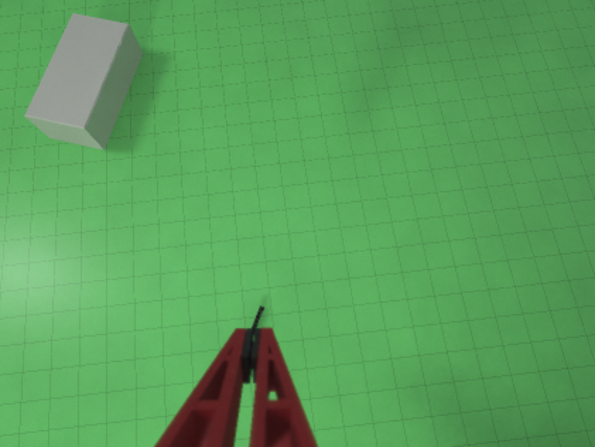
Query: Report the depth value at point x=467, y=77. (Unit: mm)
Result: Around 274 mm
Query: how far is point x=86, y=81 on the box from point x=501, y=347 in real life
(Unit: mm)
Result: Around 327 mm
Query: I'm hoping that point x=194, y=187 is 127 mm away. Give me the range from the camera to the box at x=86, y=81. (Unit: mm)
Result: Around 221 mm
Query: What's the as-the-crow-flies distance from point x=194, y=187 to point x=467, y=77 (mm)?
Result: Around 226 mm
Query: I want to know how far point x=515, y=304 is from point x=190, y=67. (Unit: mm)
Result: Around 292 mm
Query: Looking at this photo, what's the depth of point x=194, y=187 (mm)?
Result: Around 226 mm
